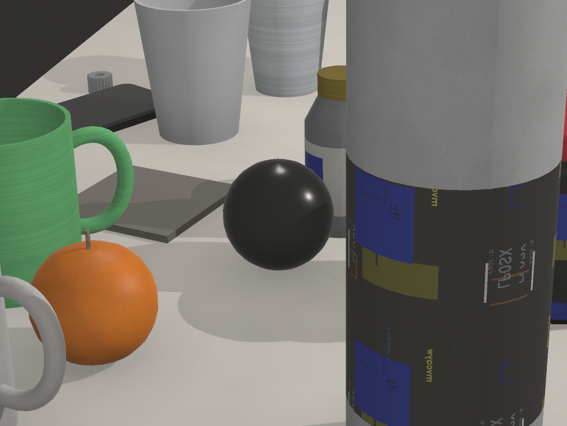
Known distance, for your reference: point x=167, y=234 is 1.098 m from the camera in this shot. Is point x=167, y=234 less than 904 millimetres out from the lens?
No
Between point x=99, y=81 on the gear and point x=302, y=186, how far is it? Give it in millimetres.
Straight line: 524 millimetres.
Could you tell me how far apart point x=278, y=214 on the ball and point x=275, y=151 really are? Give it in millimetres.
It comes to 304 millimetres.
